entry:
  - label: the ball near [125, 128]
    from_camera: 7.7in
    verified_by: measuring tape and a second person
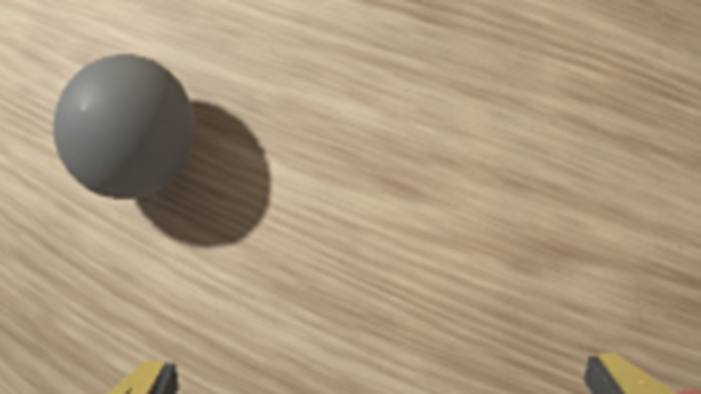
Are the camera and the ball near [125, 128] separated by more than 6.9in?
yep
